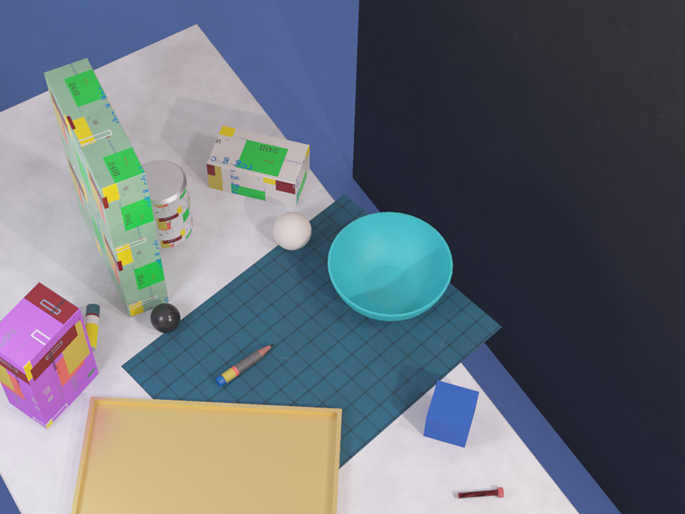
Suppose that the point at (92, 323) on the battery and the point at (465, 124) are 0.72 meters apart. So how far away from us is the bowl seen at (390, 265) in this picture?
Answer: 1.78 meters.
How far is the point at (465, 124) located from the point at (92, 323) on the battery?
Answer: 0.72 meters.
